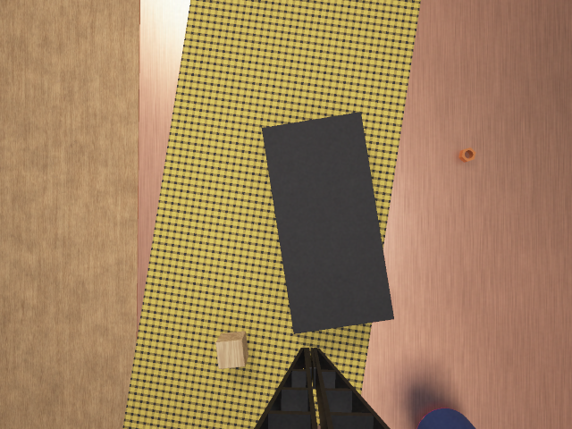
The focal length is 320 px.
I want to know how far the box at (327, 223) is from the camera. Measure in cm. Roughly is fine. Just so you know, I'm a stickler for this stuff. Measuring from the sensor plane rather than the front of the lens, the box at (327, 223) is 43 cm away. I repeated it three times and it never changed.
The depth of the box at (327, 223) is 43 cm.
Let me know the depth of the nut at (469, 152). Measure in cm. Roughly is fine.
The nut at (469, 152) sits 47 cm from the camera.
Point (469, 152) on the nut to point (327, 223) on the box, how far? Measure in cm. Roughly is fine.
A straight line from point (469, 152) on the nut to point (327, 223) on the box would be 24 cm long.
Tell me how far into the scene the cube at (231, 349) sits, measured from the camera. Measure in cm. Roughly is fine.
Along the camera's viewing axis, the cube at (231, 349) is 44 cm out.
